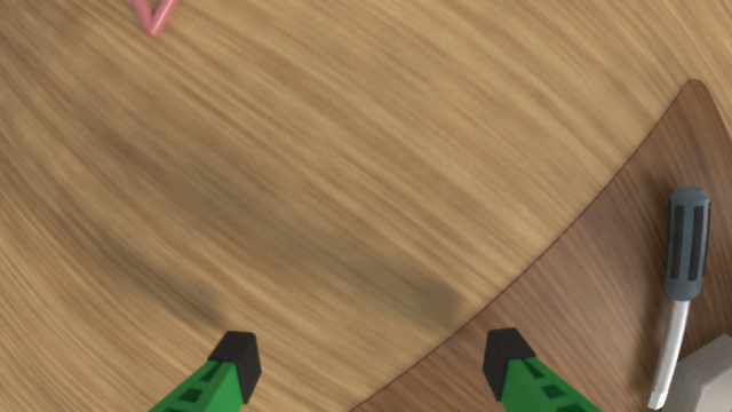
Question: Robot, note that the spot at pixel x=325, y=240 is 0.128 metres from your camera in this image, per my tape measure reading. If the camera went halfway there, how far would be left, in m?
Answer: That would be 0.064 m.

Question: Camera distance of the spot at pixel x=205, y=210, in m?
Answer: It's 0.127 m away.

